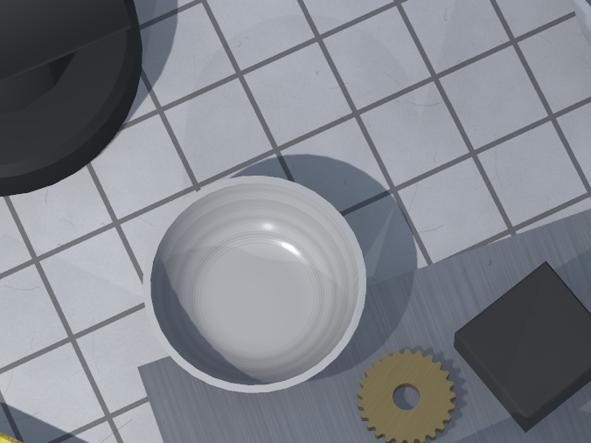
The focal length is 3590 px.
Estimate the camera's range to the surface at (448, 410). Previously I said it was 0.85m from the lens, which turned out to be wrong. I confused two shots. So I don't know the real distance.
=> Around 1.4m
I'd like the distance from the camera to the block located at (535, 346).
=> Around 1.39m
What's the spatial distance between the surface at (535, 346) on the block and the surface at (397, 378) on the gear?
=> Around 0.06m
